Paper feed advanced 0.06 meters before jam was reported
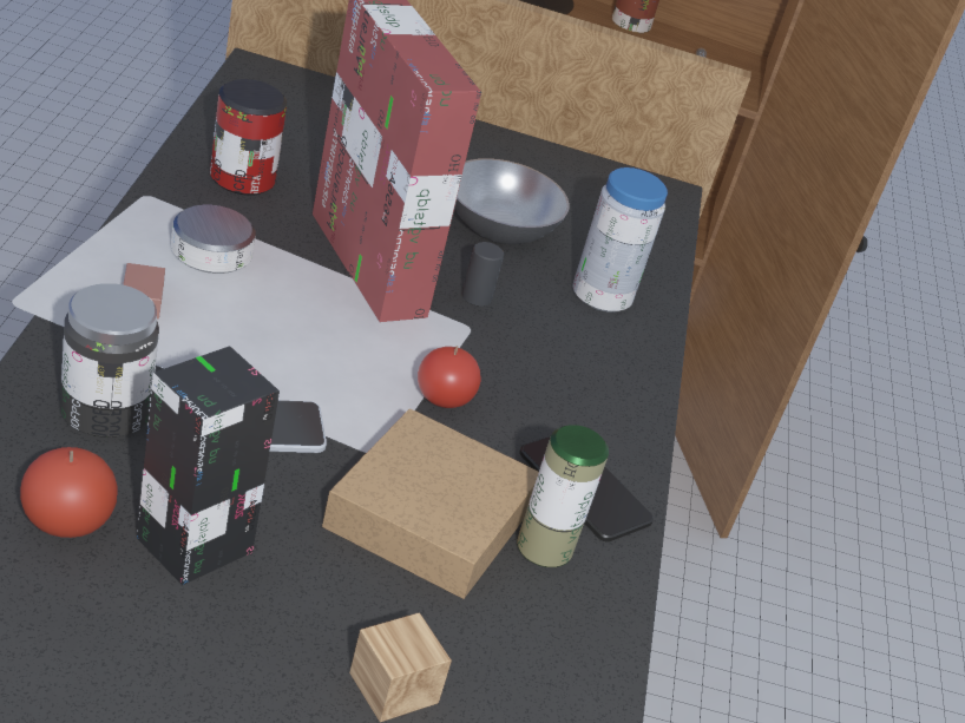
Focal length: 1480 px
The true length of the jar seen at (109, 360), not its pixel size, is 0.14 meters.
